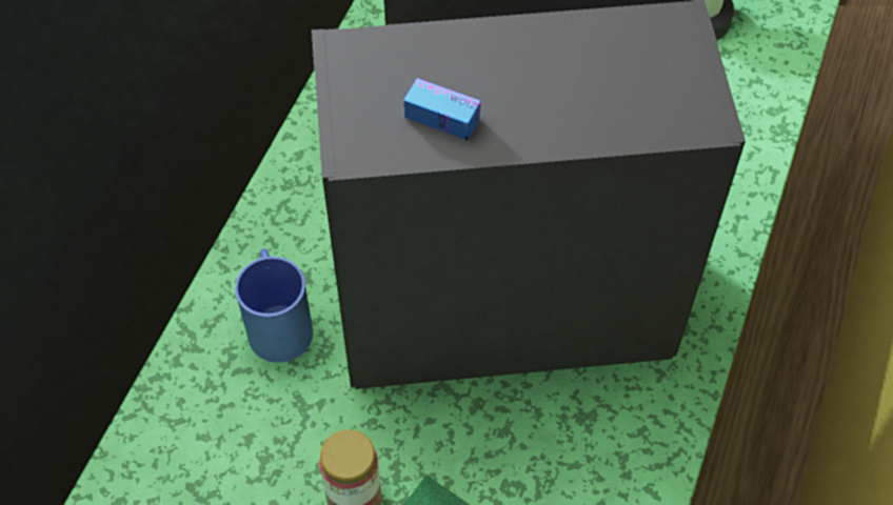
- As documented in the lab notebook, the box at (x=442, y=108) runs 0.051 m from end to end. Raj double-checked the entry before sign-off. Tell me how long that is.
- 0.051 m.
